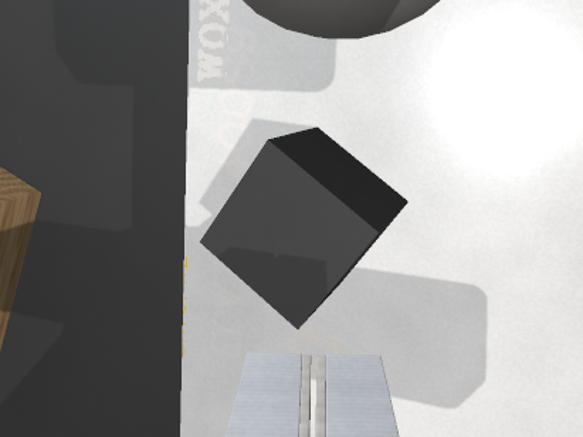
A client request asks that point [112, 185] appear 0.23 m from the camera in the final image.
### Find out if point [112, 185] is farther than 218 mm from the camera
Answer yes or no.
no

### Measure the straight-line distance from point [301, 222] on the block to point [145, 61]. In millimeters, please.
73 mm

